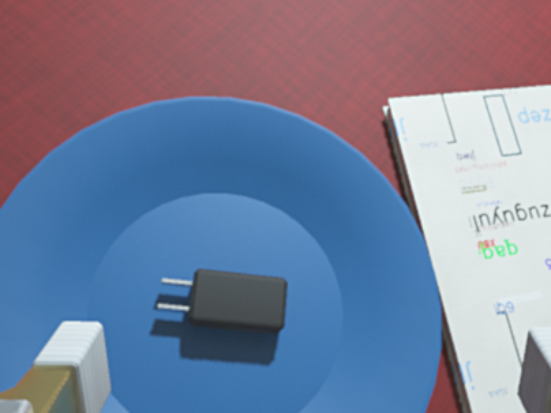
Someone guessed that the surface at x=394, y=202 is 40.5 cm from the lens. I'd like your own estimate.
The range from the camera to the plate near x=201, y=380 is 30.3 cm.
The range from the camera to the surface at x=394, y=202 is 33.3 cm.
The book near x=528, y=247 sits 35 cm from the camera.
